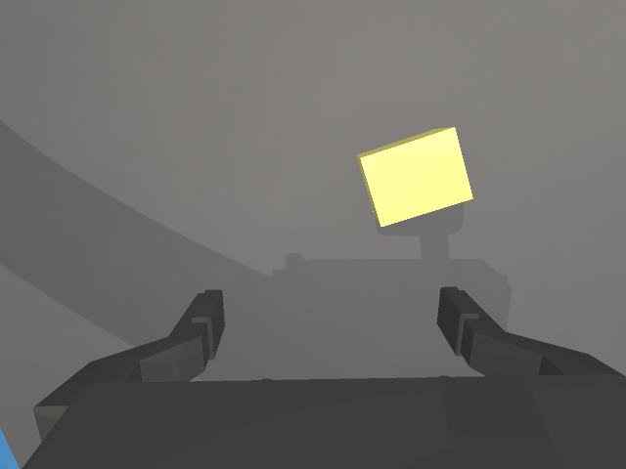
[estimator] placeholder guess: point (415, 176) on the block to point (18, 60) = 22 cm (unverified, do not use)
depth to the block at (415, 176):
20.1 cm.
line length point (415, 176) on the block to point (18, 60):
23.1 cm.
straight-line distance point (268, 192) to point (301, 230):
3 cm.
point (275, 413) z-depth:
6.7 cm.
